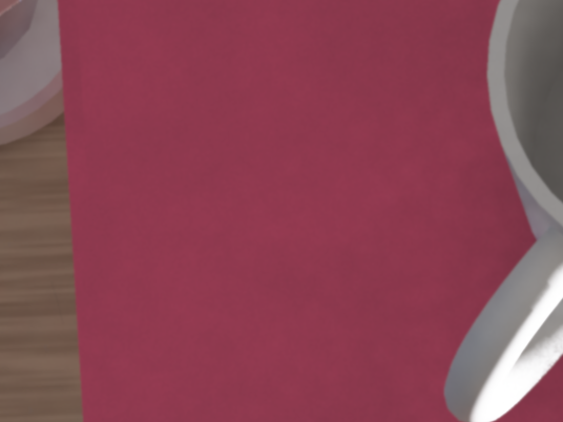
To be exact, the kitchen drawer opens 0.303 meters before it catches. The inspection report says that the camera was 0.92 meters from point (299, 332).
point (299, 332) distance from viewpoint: 0.92 meters
